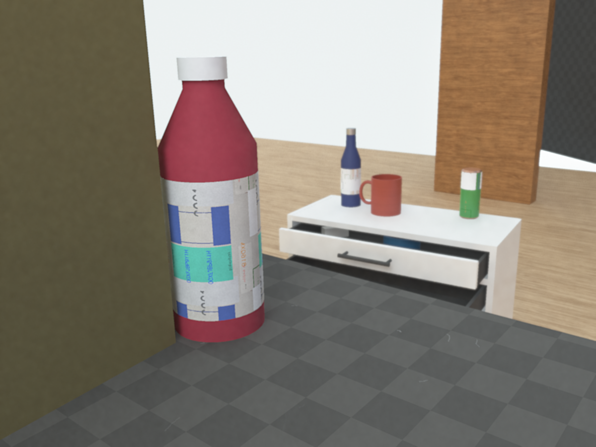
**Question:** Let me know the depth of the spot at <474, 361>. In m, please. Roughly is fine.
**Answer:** 0.34 m.

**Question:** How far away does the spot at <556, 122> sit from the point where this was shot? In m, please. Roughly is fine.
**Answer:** 4.81 m.

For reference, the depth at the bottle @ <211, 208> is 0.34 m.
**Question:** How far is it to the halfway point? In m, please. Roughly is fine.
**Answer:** 0.17 m.

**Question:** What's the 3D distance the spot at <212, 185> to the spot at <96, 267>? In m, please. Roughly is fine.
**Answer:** 0.08 m.

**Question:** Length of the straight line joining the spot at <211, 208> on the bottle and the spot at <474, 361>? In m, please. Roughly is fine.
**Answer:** 0.18 m.

